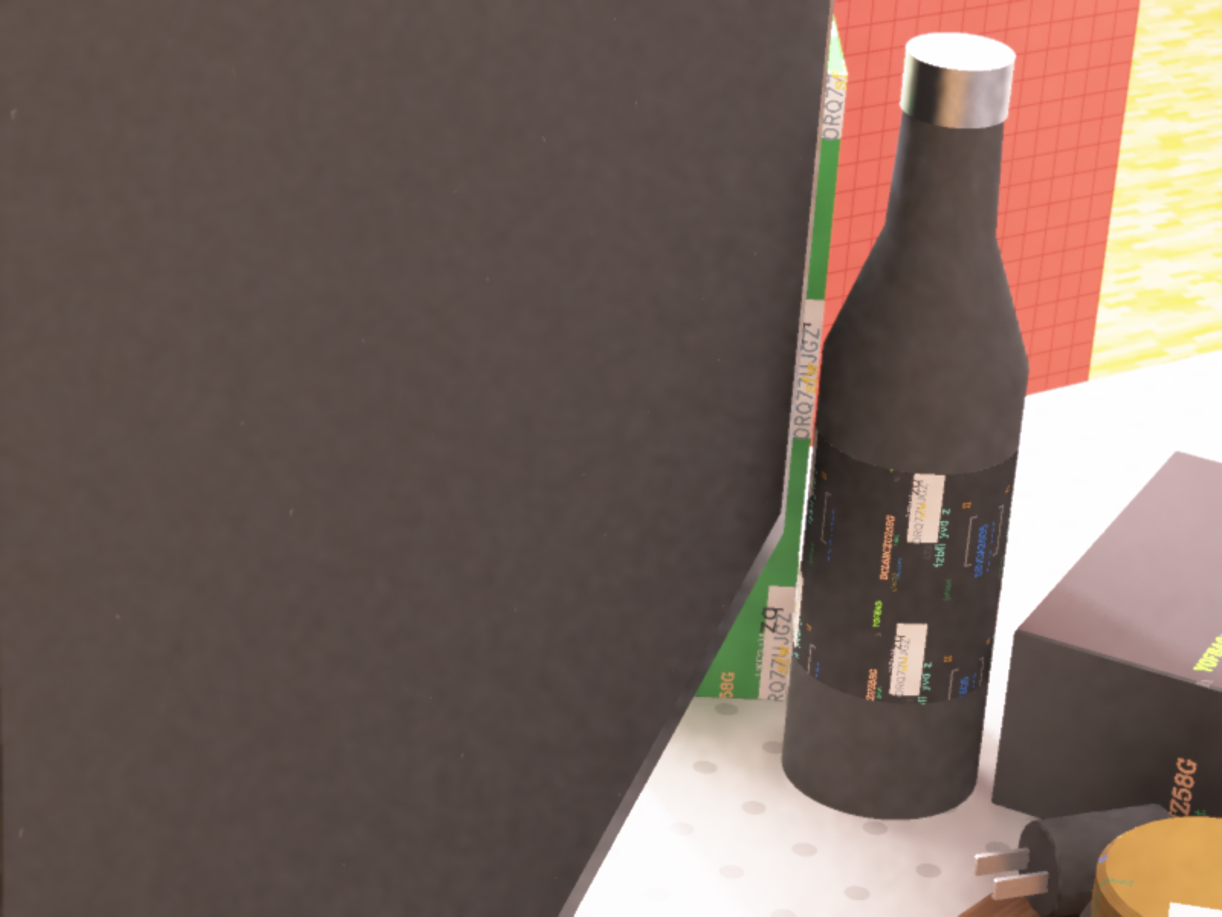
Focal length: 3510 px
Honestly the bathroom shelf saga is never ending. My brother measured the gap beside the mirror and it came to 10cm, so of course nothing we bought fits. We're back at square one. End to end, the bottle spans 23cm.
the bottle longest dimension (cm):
23
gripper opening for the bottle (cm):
6
